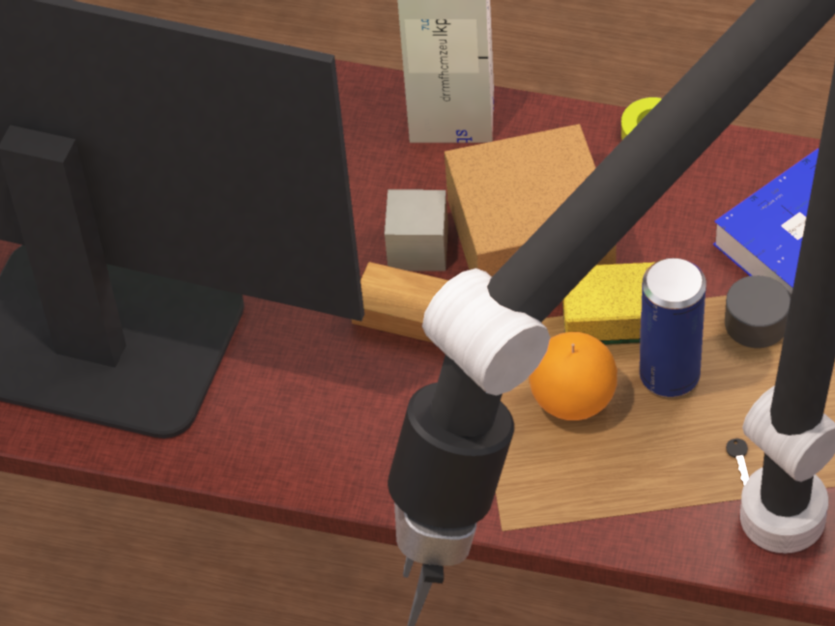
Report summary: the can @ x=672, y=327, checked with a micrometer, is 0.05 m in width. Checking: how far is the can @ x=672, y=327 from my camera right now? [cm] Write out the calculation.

True span ≈ 5.0 cm (your figure)
Edges: (641, 326), (703, 329)
Span in pixels = sqrt((703 - 641)^2 + (329 - 326)^2) = 62 px
Focal length ≈ 2530 px
Depth = focal length * true span / span in pixels = 2530 * 5.0 / 62 = 204.0 cm
